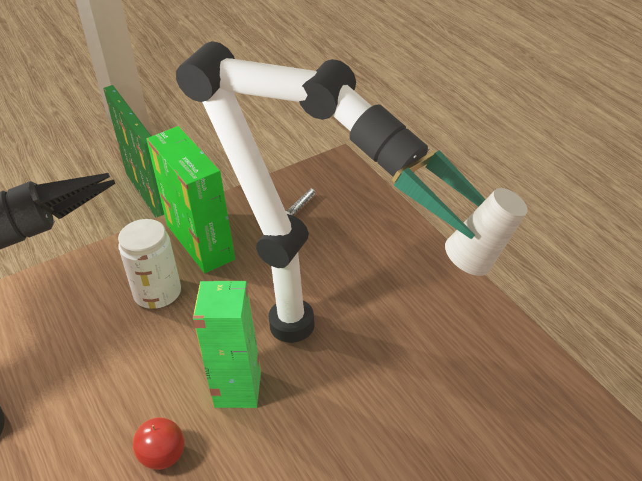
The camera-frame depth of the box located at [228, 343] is 46.7 inches.
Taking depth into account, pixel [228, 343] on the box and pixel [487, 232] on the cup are 16 inches apart.
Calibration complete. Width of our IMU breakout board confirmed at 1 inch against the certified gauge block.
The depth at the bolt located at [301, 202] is 63.8 inches.
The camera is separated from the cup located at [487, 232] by 40.6 inches.
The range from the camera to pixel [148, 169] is 105.3 inches.
